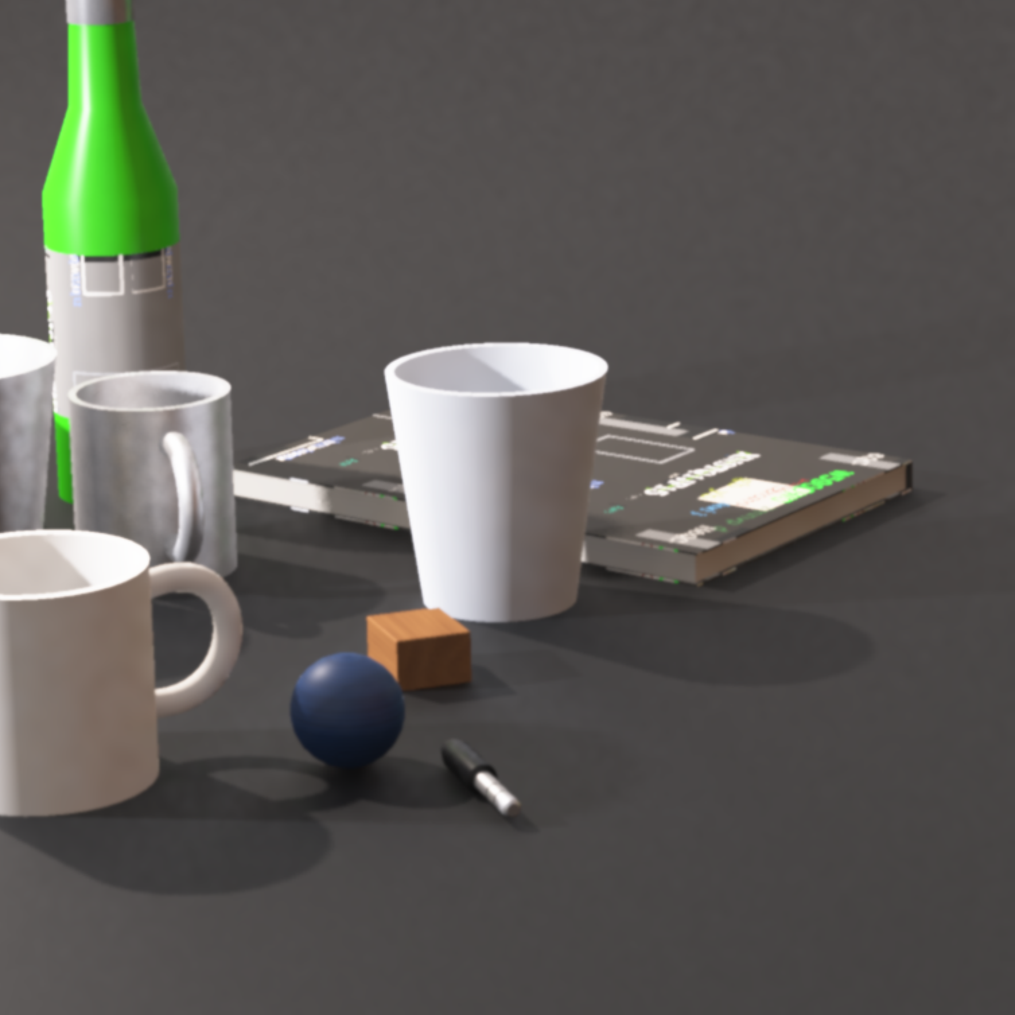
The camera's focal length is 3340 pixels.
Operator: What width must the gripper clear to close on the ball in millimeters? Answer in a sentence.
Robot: I'd estimate 39mm.
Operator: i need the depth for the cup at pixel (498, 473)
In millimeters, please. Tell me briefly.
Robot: Roughly 1282mm.
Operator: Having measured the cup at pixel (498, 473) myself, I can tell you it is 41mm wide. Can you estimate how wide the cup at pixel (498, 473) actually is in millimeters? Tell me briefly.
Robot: 41mm
